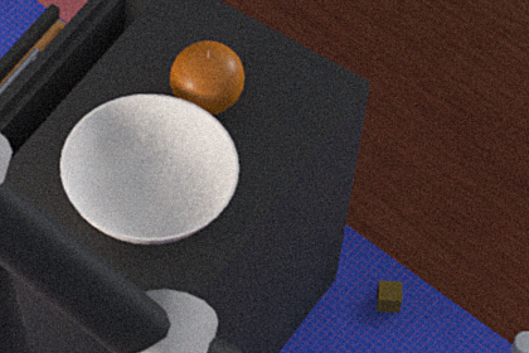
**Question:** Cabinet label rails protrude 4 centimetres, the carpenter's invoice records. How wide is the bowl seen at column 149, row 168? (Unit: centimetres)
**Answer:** Approximately 18 centimetres.

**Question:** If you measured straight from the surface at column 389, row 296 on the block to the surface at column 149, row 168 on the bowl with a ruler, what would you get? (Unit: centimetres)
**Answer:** Straight line: 50 centimetres.

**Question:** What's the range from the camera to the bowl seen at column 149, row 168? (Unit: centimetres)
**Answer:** It's roughly 238 centimetres from the lens.

